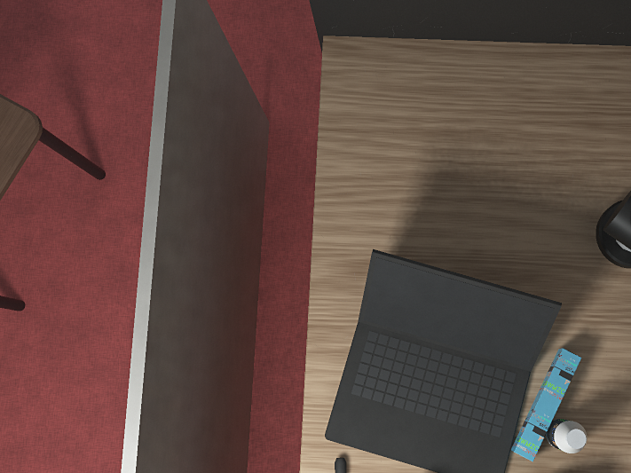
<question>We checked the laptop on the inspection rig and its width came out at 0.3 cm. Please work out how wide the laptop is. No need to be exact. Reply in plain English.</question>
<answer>That 0.3 cm doesn't fit this picture. I'd estimate 0.3 meters.</answer>
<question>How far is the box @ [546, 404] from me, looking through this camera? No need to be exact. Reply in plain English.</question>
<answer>About 1.6 meters from the camera.</answer>
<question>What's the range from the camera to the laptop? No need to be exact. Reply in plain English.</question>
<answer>Maybe 1.6 meters.</answer>
